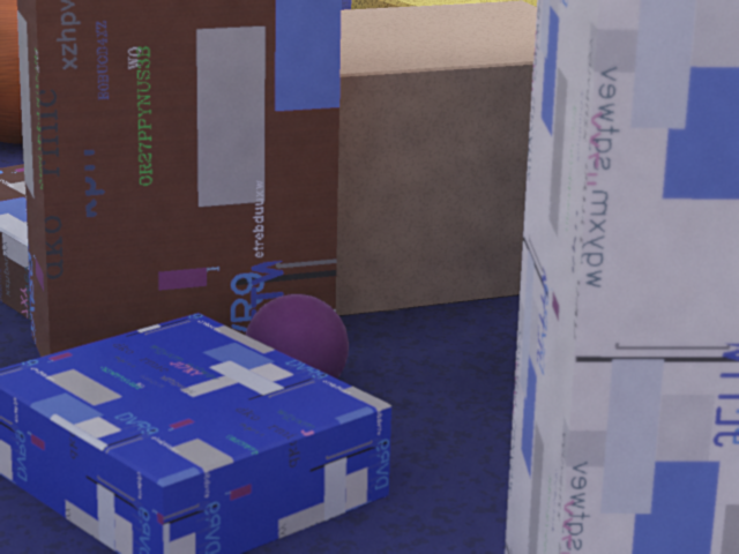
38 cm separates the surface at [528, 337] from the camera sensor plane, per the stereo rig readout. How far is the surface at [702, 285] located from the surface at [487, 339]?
~24.8 cm
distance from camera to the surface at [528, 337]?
38 cm
